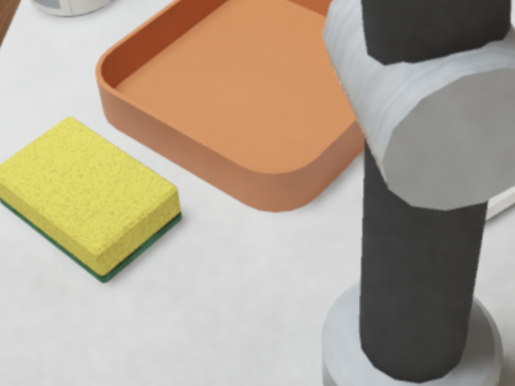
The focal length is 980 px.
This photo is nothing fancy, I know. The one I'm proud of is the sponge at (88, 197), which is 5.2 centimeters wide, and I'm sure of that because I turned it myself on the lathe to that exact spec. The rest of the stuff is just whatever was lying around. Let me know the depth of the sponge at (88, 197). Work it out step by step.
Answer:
Physical span ~ 5.2 cm, as given
Opposite edges: (50, 241), (121, 149)
Apparent span = sqrt((121 - 50)**2 + (241 - 149)**2) = 116 px
Distance from the camera = focal length * physical span / apparent span = 980 * 5.2 / 116 = 43.9 cm
